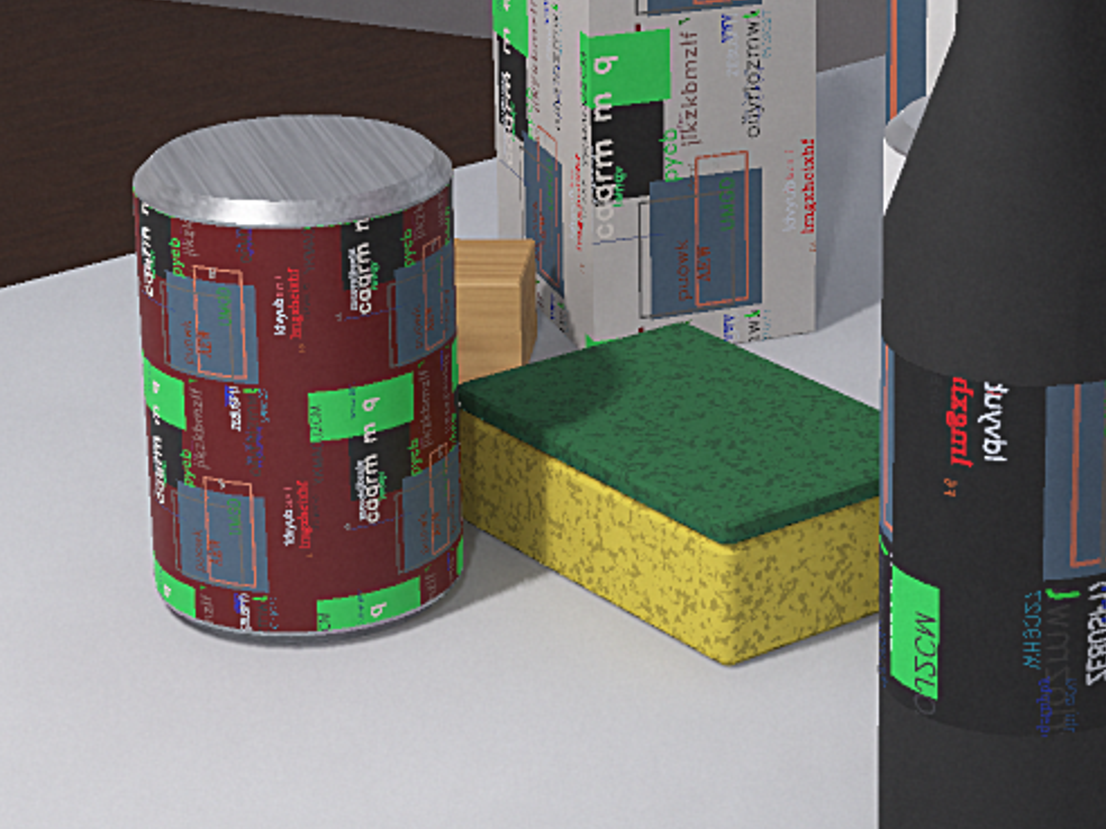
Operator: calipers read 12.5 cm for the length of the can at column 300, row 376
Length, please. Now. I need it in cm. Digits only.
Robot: 12.5
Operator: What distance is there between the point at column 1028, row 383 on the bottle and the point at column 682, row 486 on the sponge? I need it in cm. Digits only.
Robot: 17
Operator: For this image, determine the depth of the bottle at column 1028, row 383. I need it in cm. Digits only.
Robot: 68.5
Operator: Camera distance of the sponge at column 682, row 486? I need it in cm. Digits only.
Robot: 83
